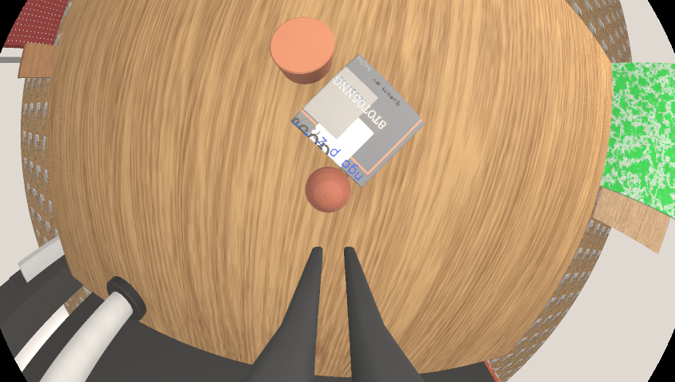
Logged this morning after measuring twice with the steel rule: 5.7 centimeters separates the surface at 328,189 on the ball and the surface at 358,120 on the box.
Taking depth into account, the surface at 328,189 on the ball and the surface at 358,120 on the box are 5.7 centimeters apart.
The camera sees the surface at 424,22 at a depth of 16.6 centimeters.
